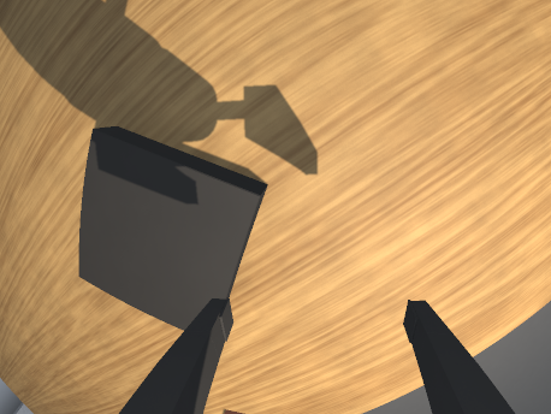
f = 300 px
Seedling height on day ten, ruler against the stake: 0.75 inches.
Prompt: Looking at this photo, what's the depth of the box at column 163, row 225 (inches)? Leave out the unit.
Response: 9.1

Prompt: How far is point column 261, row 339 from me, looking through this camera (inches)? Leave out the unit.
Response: 11.8

